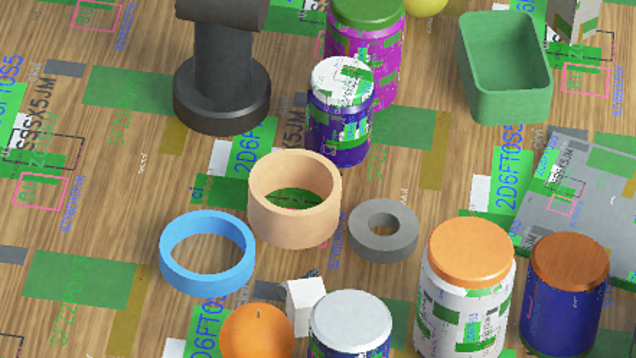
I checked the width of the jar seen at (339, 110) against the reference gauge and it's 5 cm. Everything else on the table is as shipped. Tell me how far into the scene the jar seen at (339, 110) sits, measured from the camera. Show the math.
Real size ≈ 5.0 cm (given)
Edges: (306, 109), (372, 114)
Size in the image = √((372 - 306)² + (114 - 109)²) = 66 px
Focal length ≈ 2280 px
Depth = focal length × real size / size in the image = 2280 × 5.0 / 66 = 172.7 cm
